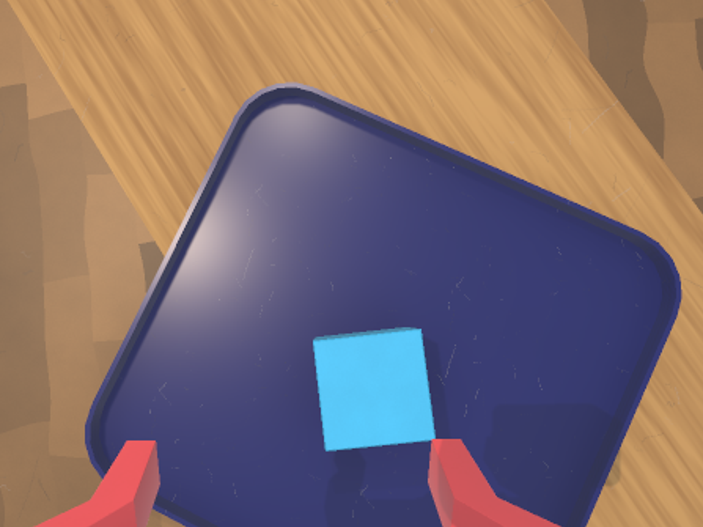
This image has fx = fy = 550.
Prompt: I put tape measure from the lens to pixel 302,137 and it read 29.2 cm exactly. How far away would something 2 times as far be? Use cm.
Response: 58.4 cm

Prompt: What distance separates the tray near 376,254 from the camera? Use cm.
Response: approximately 28.8 cm

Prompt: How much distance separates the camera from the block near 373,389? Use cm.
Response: approximately 23.5 cm

